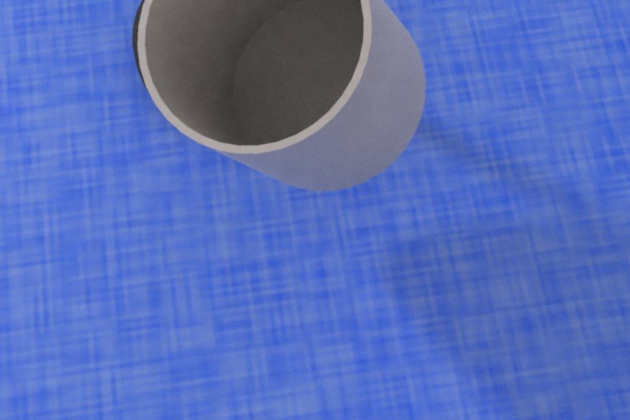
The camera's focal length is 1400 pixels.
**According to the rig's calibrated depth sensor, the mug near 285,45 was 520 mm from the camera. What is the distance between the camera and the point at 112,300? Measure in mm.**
536 millimetres

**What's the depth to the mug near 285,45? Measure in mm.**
520 millimetres

